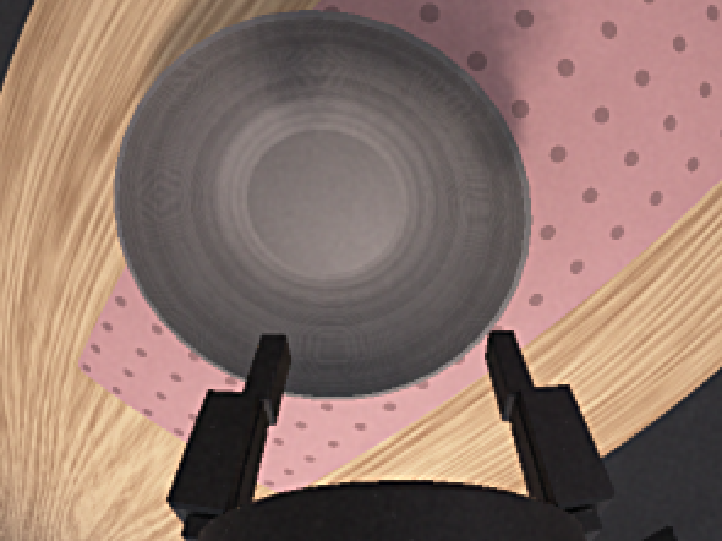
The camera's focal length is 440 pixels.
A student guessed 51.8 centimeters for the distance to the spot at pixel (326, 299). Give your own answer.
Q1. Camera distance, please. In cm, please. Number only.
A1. 23.8

